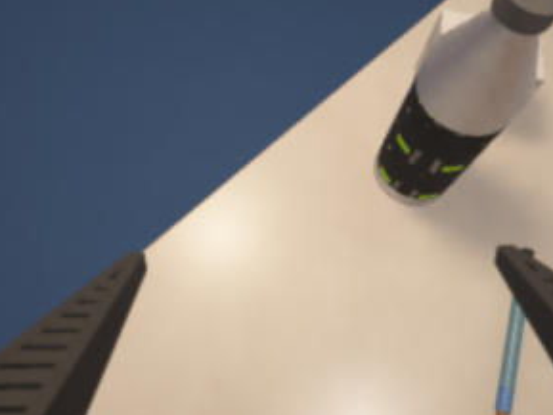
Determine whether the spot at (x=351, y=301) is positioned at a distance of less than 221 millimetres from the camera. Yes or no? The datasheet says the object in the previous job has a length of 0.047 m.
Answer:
No.
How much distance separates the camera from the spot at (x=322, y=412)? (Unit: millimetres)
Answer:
317 millimetres.
